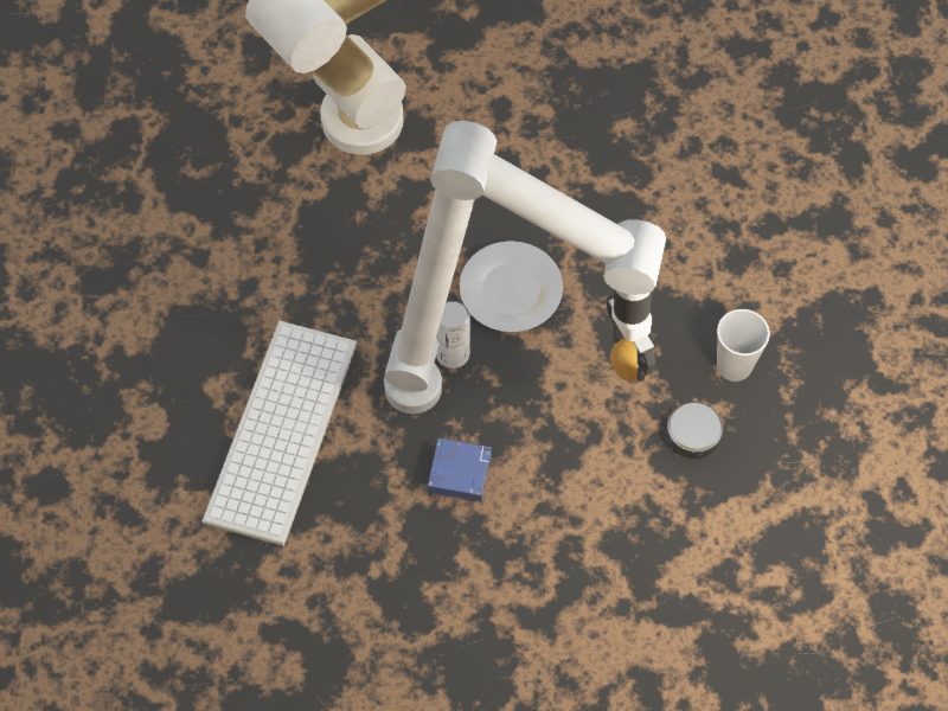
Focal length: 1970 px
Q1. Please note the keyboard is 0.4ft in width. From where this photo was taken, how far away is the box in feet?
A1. approximately 9.2ft

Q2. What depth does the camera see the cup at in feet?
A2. approximately 9.5ft

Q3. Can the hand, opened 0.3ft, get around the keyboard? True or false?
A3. false

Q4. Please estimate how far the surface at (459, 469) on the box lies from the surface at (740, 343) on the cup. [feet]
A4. approximately 1.5ft

